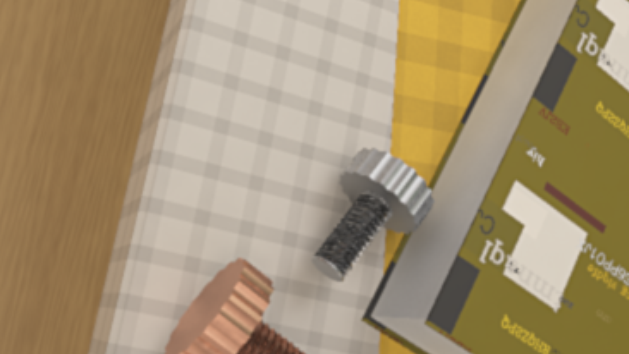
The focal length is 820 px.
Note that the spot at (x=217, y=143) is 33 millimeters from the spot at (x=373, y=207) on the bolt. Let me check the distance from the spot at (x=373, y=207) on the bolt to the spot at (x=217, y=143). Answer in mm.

33

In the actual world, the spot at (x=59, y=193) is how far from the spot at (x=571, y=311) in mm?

621

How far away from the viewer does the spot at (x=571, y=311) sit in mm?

157

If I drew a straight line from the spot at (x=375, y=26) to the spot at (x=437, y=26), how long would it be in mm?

16

